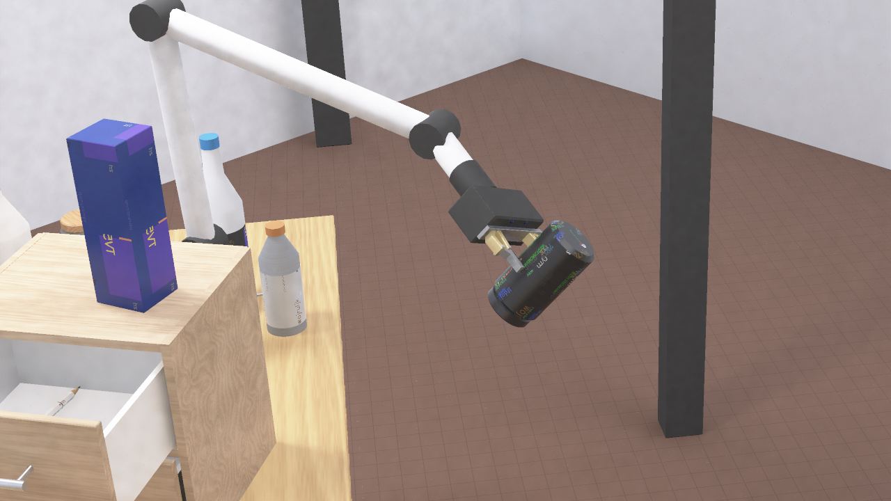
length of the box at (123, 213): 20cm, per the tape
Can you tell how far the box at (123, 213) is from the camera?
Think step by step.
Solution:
True size = 20.0 cm (your figure)
Opposite edges: (106, 119), (138, 311)
Apparent size = sqrt((138 - 106)^2 + (311 - 119)^2) = 195 px
Focal length: about 1400 px
Depth = focal length * true size / apparent size = 1400 * 20.0 / 195 = 143.6 cm
